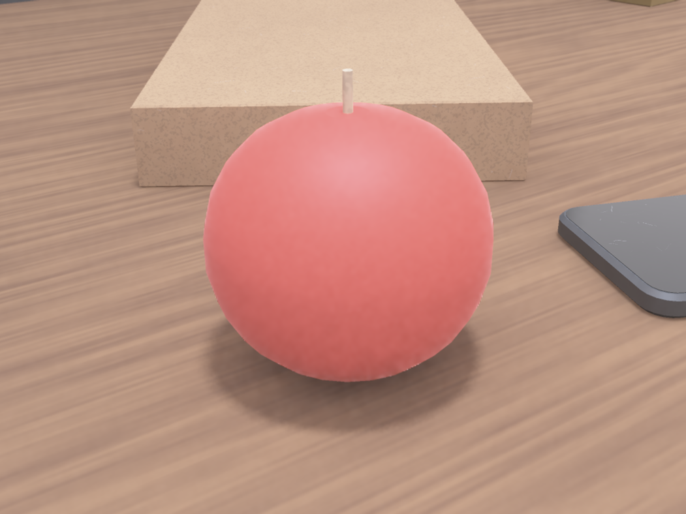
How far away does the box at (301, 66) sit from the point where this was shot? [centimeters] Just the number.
38.4
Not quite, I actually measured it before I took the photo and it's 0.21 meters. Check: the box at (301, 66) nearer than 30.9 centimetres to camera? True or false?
True.
